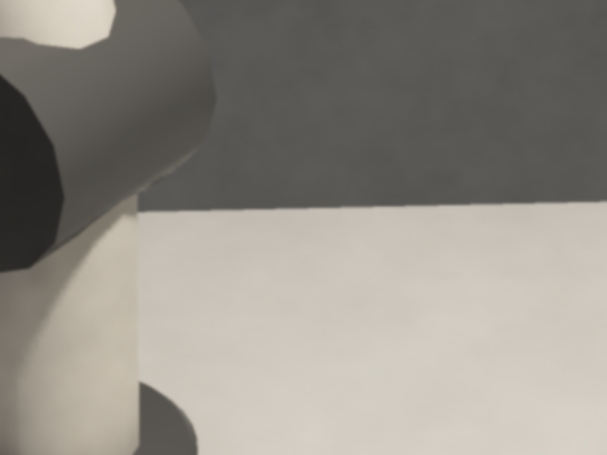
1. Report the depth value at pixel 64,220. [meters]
I'd estimate 0.844 meters.
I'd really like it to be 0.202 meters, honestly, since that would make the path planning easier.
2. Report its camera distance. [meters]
Pixel 64,220 sits about 0.844 meters away.
